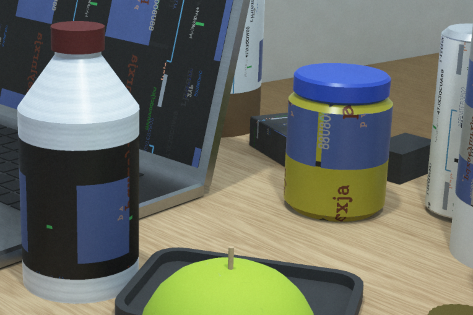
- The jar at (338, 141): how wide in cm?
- ~7.1 cm
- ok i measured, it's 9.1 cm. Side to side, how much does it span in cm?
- 9.1 cm
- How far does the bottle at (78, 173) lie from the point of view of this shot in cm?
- ~68.7 cm
